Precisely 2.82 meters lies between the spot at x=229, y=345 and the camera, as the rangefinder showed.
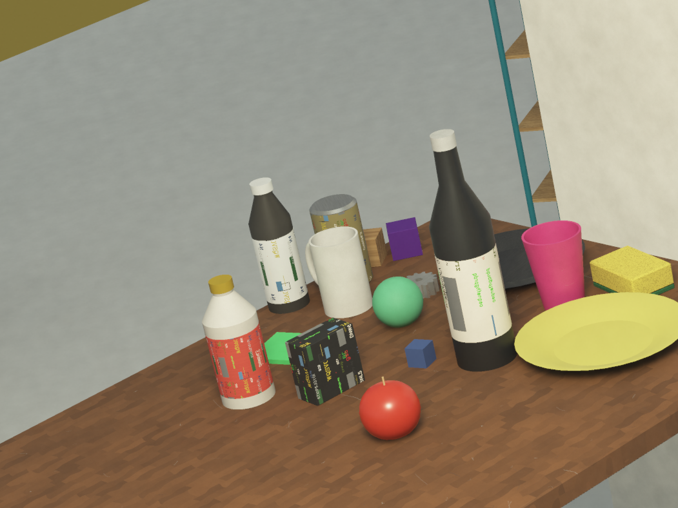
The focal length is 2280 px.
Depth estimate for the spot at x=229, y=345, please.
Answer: 2.82 meters
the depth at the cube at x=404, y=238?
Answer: approximately 3.19 meters
